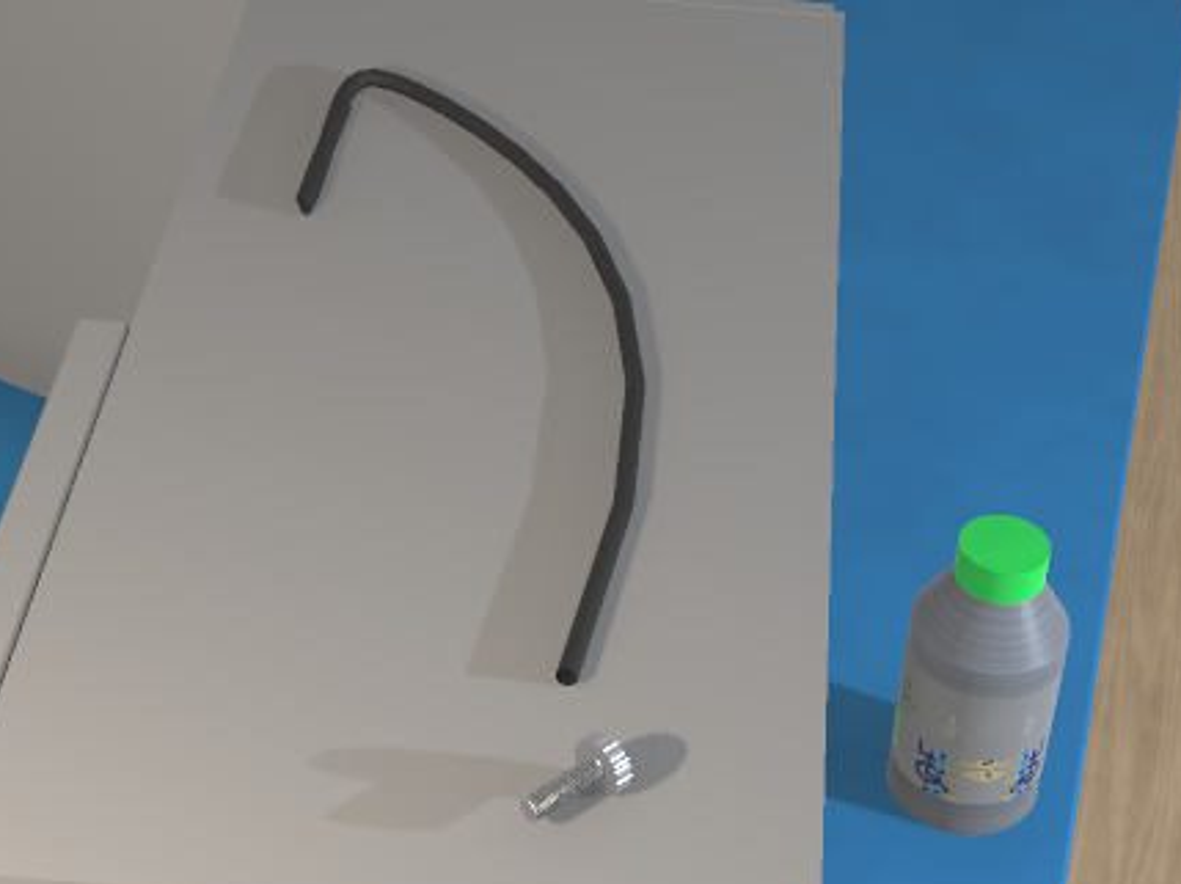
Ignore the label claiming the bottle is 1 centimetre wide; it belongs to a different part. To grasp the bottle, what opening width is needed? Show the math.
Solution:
Distance ~ 90.2 cm
Endpoints: (903, 661), (1058, 687)
Span in pixels = sqrt((1058 - 903)**2 + (687 - 661)**2) = 157 px
Focal length ~ 2730 px
Physical span = distance * span in pixels / focal length = 90.2 * 157 / 2730 = 5.2 cm
